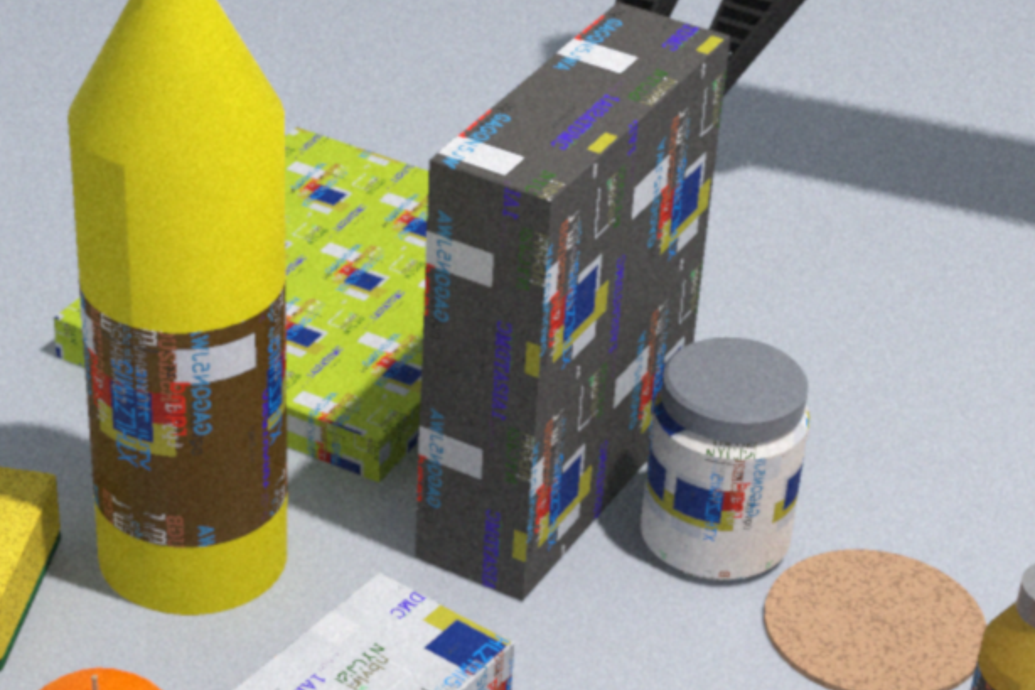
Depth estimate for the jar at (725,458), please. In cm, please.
Approx. 111 centimetres.

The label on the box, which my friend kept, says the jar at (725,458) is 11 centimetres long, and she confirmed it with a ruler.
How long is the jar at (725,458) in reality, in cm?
11 centimetres.

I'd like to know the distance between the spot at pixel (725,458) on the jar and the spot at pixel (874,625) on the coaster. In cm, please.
Approx. 10 centimetres.

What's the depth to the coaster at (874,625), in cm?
Approx. 112 centimetres.

